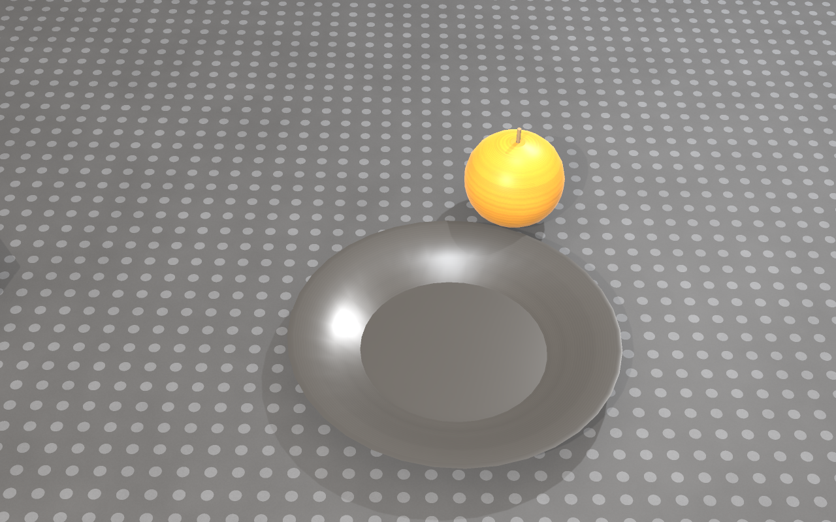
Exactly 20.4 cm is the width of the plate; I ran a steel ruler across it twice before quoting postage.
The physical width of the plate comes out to 20.4 cm.
